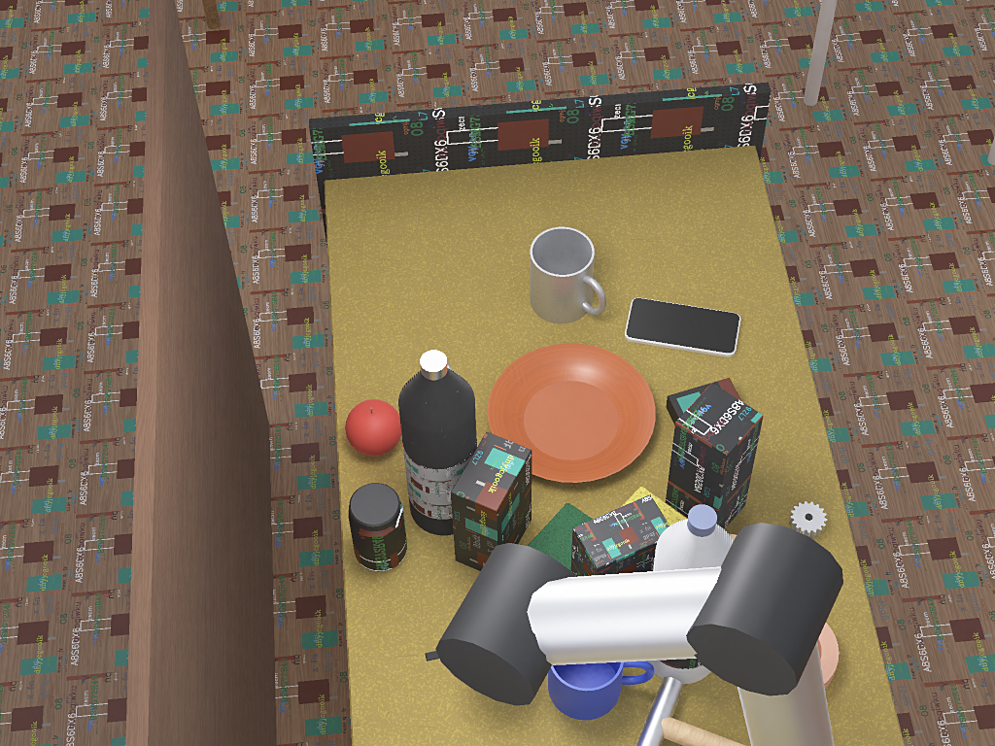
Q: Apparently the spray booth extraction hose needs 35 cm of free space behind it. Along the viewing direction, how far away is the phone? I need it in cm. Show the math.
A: Actual span ≈ 14.8 cm
Edge pixels: (628, 318), (737, 336)
Apparent span = √((737 - 628)² + (336 - 318)²) = 110 px
Focal length ≈ 1700 px
Depth = focal length × actual span / apparent span = 1700 × 14.8 / 110 = 228.7 cm
